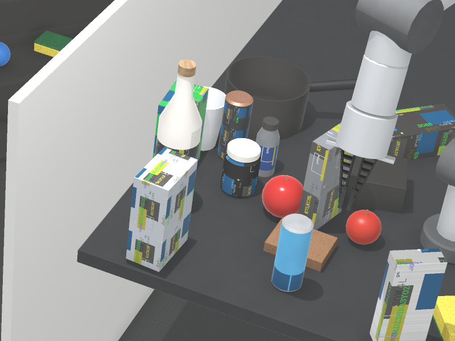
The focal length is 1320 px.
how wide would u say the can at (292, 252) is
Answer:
roughly 0.05 meters
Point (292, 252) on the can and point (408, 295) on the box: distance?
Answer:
roughly 0.21 meters
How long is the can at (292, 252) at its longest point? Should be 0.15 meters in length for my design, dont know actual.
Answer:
roughly 0.14 meters
